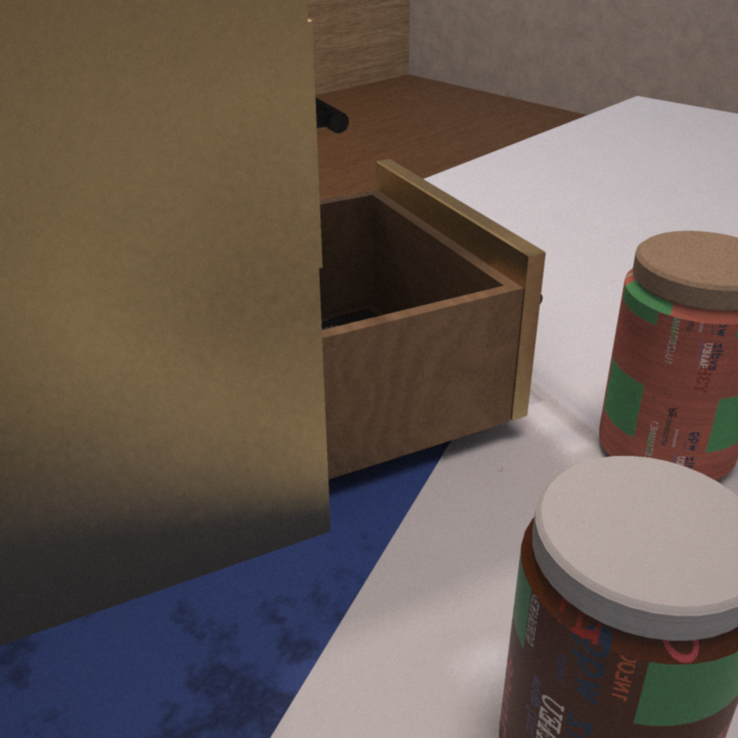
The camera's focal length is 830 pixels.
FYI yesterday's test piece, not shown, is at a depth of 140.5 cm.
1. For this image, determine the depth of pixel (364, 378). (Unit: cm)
46 cm
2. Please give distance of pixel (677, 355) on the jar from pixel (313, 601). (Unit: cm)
23.7 cm
